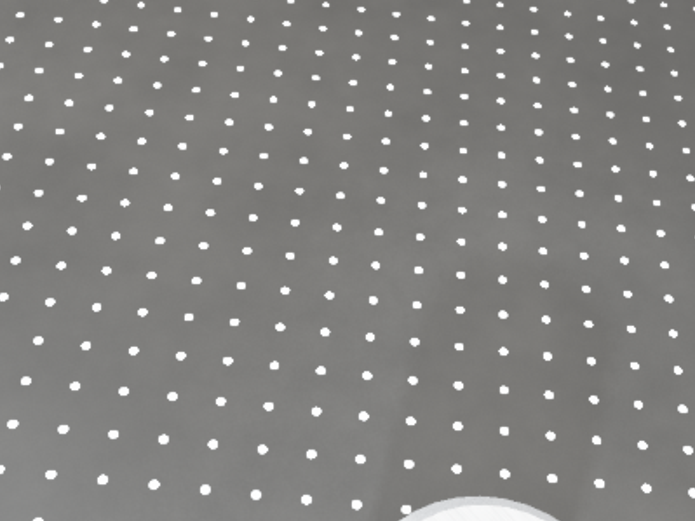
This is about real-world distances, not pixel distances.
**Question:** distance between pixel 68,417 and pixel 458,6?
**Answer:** 0.298 m

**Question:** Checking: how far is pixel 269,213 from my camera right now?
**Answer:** 0.442 m

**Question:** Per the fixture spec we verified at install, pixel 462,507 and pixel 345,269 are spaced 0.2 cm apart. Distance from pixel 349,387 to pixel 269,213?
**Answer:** 0.092 m

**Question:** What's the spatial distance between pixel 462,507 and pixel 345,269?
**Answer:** That 0.2 cm doesn't fit this picture. I'd estimate 0.202 m.

